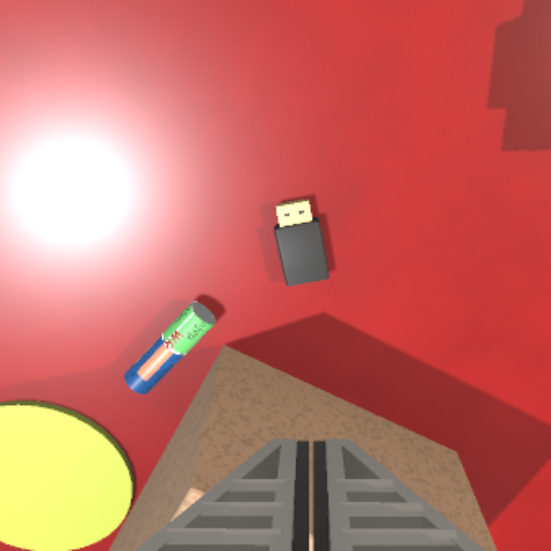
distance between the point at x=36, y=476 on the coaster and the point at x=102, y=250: 13.2 centimetres
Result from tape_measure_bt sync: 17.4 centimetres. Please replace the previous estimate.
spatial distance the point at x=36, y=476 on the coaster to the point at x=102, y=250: 17.4 centimetres
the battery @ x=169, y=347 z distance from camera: 33.3 centimetres
